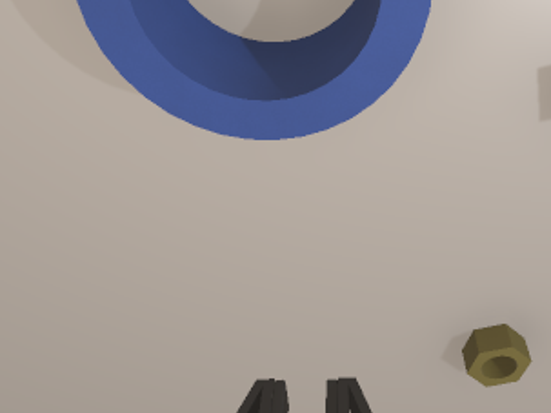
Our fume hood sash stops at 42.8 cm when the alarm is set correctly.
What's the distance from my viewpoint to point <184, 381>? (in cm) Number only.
38.9

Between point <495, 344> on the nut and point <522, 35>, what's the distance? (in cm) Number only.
17.6

